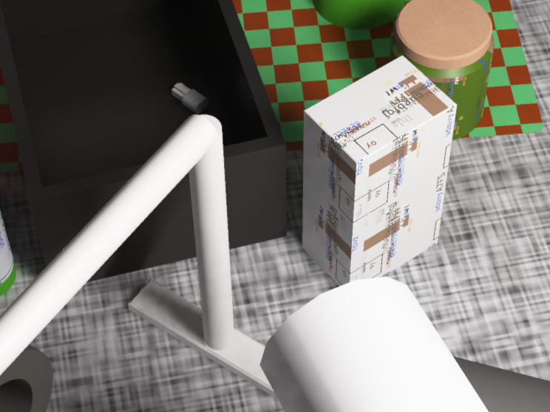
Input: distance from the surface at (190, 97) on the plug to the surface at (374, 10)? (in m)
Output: 0.2 m.
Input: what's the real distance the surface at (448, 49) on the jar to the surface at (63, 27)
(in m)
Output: 0.38 m.
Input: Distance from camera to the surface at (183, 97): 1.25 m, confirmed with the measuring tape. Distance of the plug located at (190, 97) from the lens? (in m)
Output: 1.25 m.
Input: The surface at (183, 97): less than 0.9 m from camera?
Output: No.
